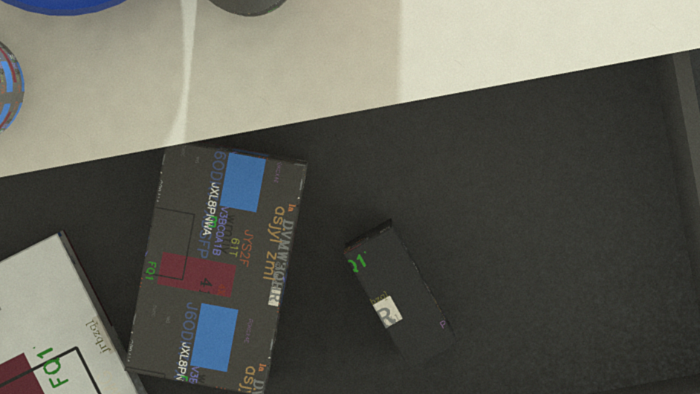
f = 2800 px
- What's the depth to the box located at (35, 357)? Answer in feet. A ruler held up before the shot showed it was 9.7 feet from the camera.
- 9.7 feet
